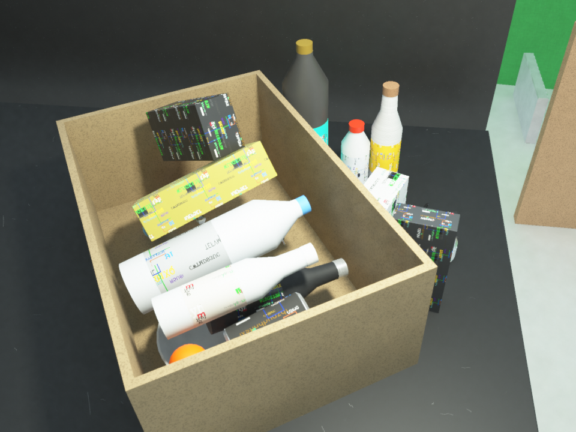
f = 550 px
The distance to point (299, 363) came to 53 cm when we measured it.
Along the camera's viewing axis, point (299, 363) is 53 cm out.
